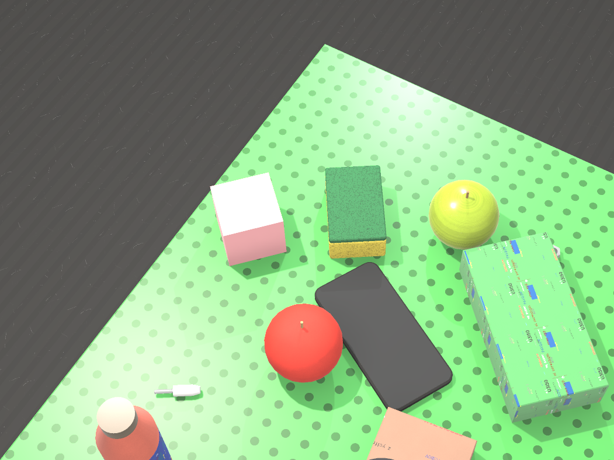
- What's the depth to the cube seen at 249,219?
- Roughly 100.4 centimeters
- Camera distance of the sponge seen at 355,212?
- Roughly 102.9 centimeters
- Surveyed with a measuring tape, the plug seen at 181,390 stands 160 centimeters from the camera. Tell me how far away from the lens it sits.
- 160 centimeters
